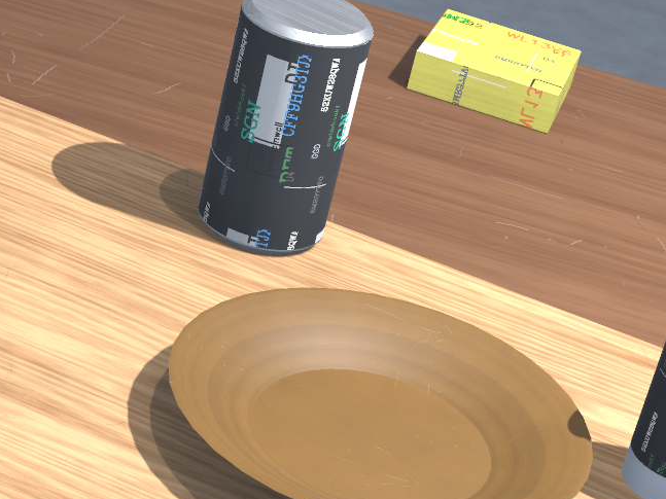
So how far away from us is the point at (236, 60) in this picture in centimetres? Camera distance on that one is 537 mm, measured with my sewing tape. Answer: 53.7 cm.
